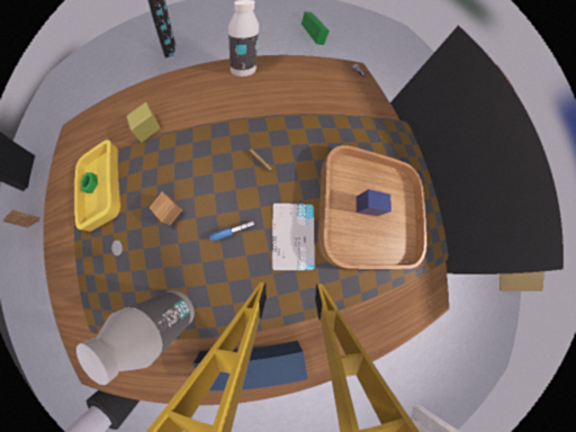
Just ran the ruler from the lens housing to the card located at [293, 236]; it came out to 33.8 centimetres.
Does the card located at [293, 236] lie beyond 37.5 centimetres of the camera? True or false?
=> False.
